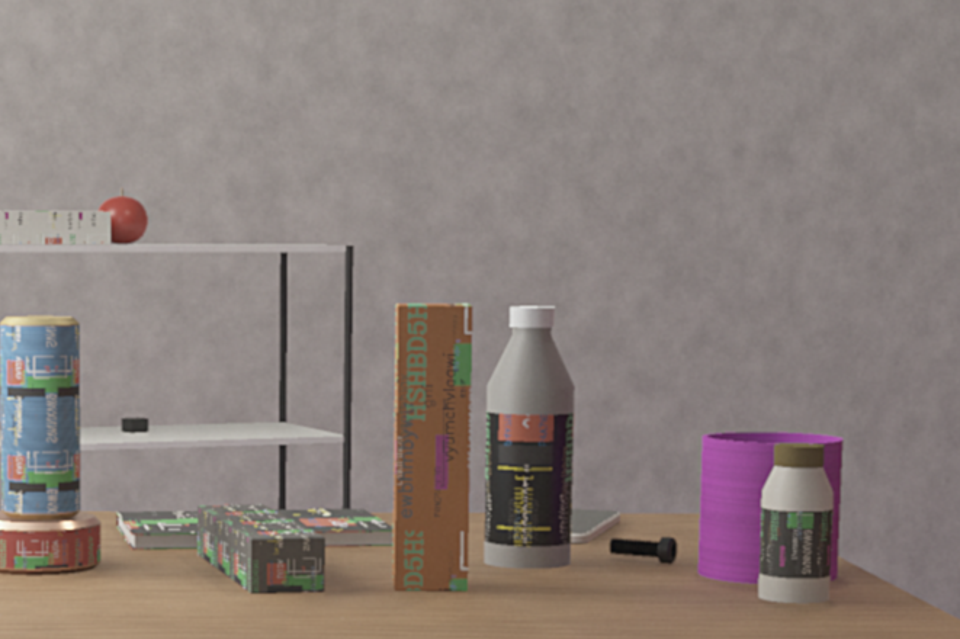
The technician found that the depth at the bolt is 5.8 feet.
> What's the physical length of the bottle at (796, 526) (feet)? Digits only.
0.4
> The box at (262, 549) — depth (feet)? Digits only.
5.3
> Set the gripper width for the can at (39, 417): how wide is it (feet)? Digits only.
0.2
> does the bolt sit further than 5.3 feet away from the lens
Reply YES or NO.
YES.
